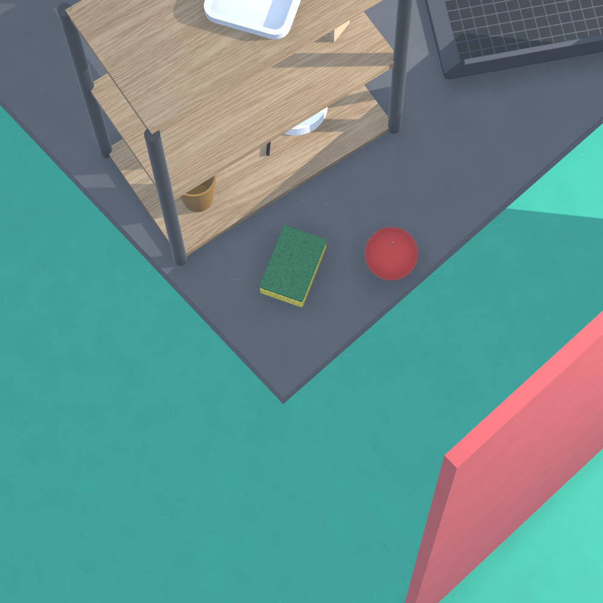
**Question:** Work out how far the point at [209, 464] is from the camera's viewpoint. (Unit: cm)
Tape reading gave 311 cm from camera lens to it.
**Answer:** That's 311 cm.

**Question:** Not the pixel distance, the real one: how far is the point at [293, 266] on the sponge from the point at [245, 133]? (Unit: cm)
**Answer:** I get 24 cm.

